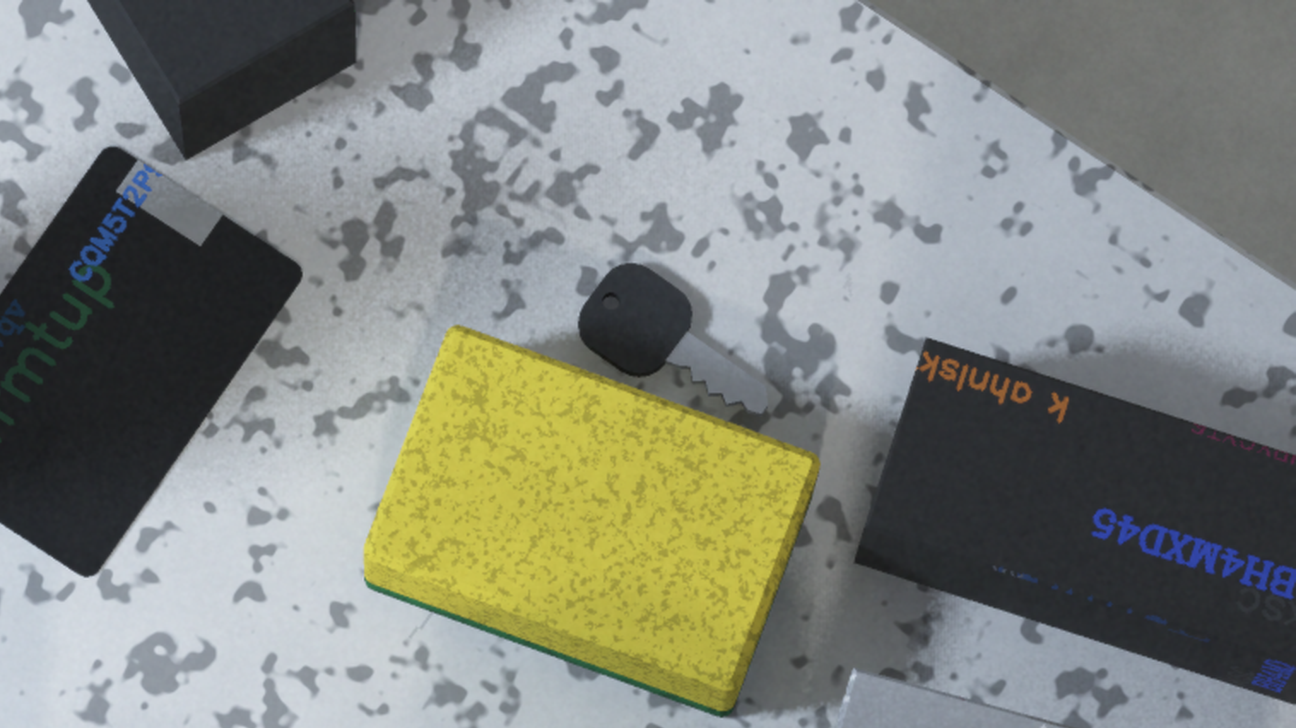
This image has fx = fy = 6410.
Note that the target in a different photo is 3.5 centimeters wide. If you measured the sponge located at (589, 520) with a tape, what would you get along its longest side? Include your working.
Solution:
Distance ≈ 138.7 cm
Opposite edges: (400, 451), (777, 589)
Size in the image = √((777 - 400)² + (589 - 451)²) = 401 px
Actual size = distance · size in the image / focal length = 138.7 · 401 / 6410 = 8.7 cm
